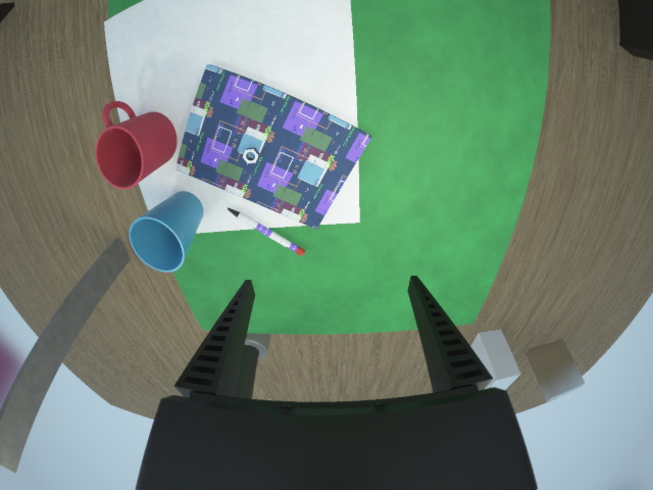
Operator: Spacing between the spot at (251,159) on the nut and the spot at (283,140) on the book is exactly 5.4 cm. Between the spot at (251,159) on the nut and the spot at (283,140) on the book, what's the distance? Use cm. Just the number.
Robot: 5.4
